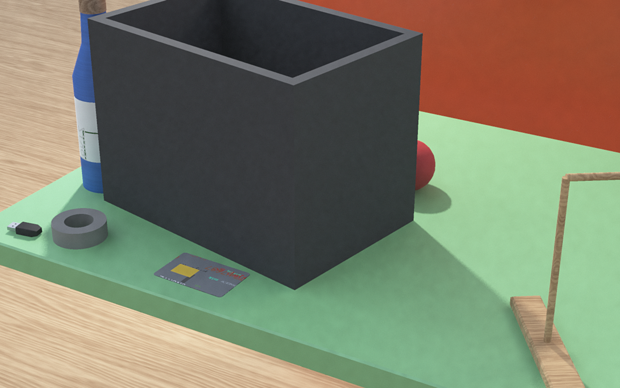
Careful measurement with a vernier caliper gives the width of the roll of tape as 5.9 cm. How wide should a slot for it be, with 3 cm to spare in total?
8.9 cm
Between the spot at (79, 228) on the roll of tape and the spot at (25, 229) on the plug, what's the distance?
6.7 cm
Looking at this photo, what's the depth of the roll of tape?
120.1 cm
